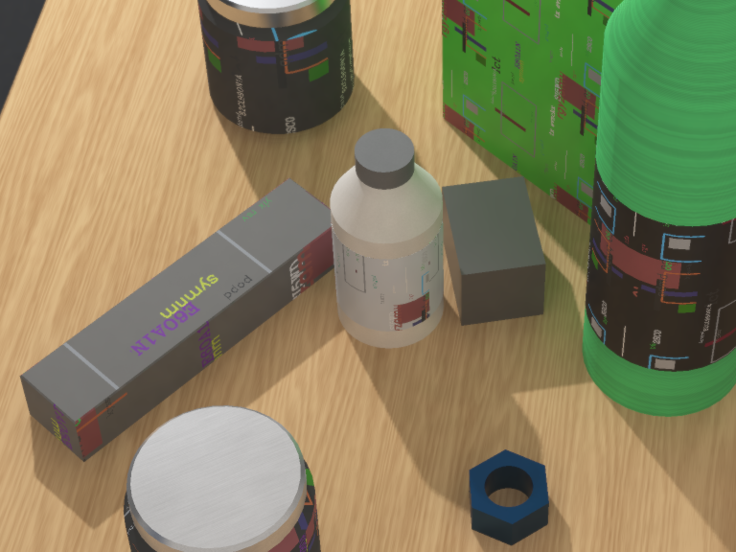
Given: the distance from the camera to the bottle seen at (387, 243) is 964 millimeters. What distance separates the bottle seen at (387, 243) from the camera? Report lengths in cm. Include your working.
Distance from the camera = 96.4 cm (from the question)
Answer: 96.4 cm
